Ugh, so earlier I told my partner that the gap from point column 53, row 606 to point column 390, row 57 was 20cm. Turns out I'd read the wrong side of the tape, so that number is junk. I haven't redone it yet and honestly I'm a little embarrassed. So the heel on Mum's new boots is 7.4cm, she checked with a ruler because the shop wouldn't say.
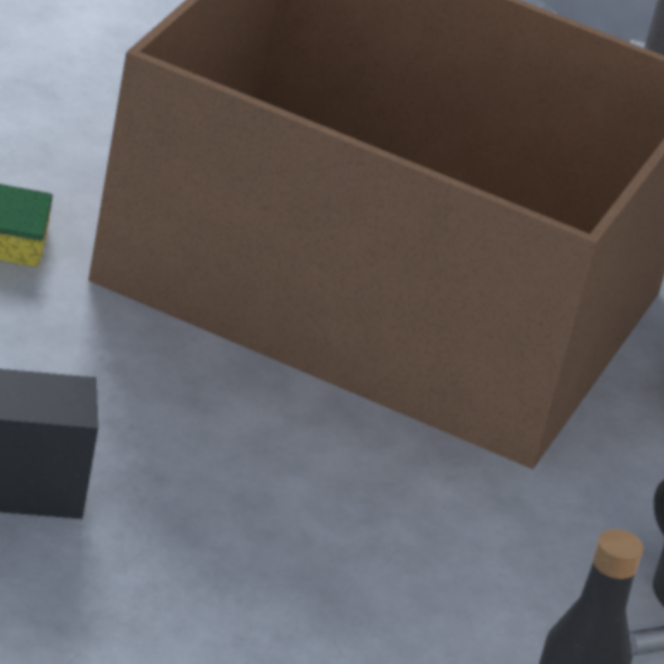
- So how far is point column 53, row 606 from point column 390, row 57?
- 67cm
